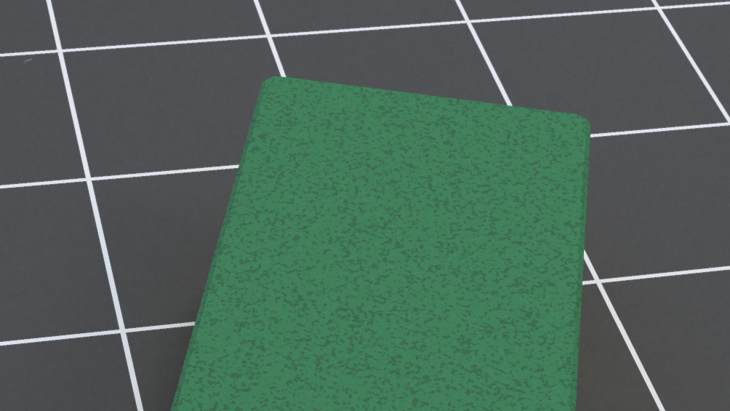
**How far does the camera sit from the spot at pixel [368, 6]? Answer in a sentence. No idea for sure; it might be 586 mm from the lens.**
The depth of the spot at pixel [368, 6] is 498 mm.

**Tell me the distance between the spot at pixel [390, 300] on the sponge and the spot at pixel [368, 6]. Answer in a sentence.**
The vector from the spot at pixel [390, 300] on the sponge to the spot at pixel [368, 6] has a length of 159 mm.

